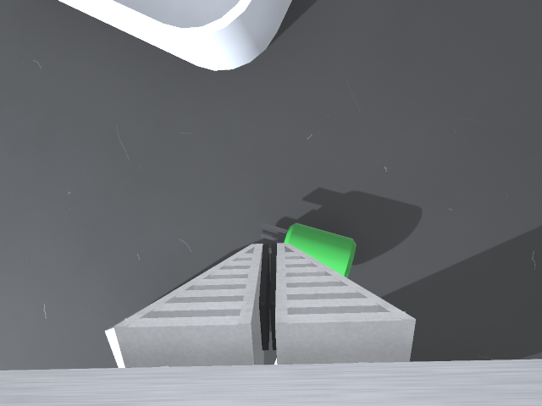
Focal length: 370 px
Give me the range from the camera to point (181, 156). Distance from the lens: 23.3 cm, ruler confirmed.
I'll go with the given 23.3 cm.
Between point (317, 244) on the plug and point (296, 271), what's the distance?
10.6 cm
